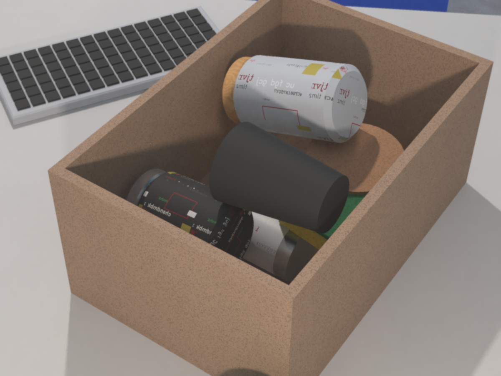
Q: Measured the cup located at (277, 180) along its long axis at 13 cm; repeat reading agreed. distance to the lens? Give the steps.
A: Physical span ≈ 13.0 cm (your figure)
Edges: (215, 155), (346, 199)
Span in the image = sqrt((346 - 215)^2 + (199 - 155)^2) = 138 px
Focal length ≈ 960 px
Distance from the camera = focal length * physical span / span in the image = 960 * 13.0 / 138 = 90.4 cm
